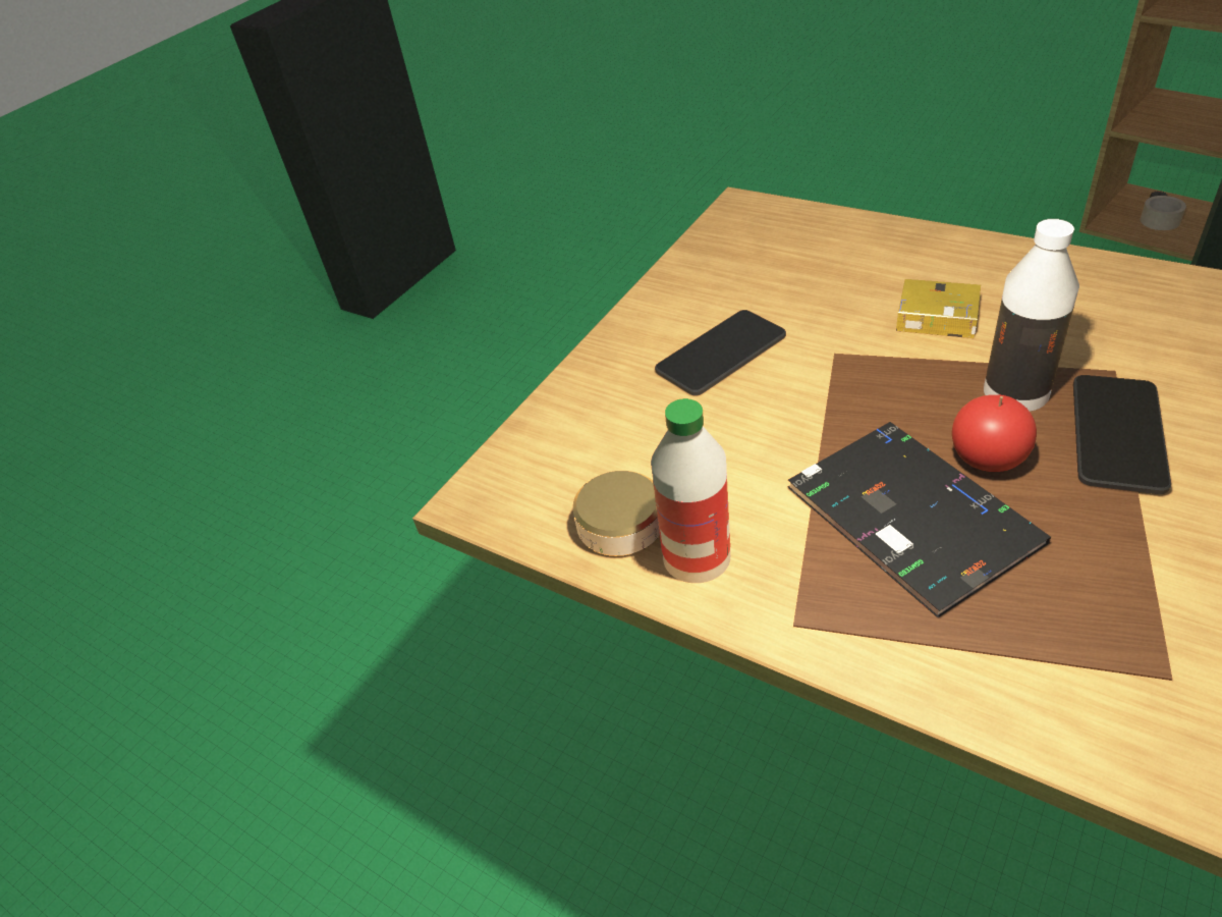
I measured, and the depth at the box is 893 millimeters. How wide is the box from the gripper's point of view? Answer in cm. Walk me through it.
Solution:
Depth = 89.3 cm, as given
Endpoints: (900, 304), (977, 311)
Span in pixels = sqrt((977 - 900)^2 + (311 - 304)^2) = 77 px
Focal length: about 910 px
Physical span = depth * span in pixels / focal length = 89.3 * 77 / 910 = 7.6 cm
